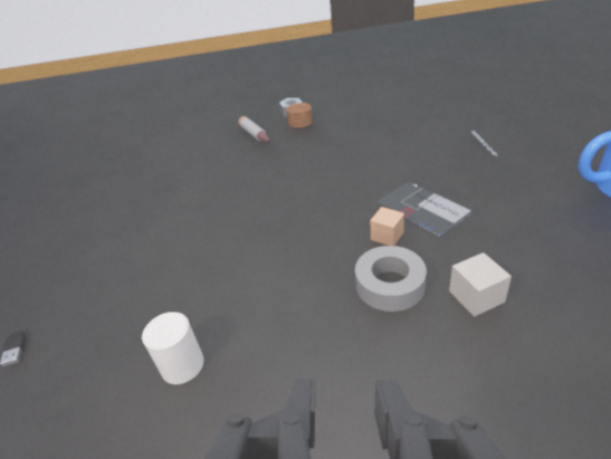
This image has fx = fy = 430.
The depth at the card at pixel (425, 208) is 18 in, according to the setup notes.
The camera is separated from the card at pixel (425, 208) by 18 in.
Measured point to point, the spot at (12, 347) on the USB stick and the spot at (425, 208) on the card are 15.6 in apart.
